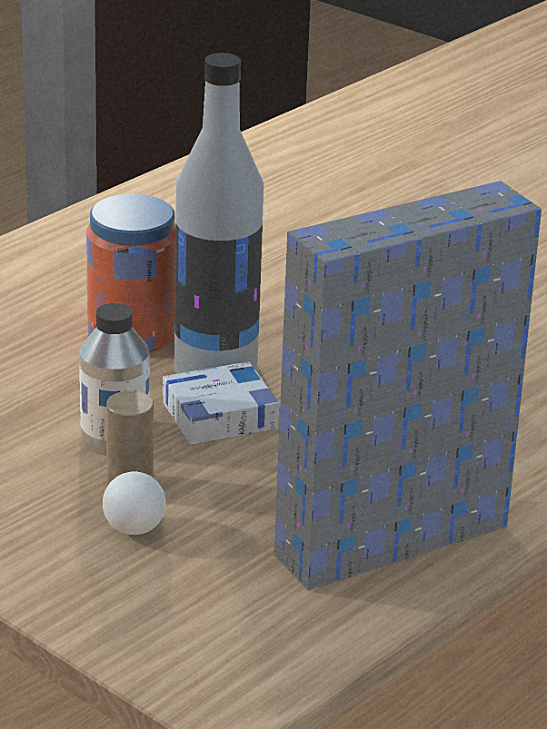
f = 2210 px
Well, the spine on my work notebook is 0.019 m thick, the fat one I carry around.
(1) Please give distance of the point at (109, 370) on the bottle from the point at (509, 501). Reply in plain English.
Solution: ~0.35 m
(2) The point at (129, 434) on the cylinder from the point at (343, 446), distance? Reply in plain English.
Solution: I'd say 0.21 m.
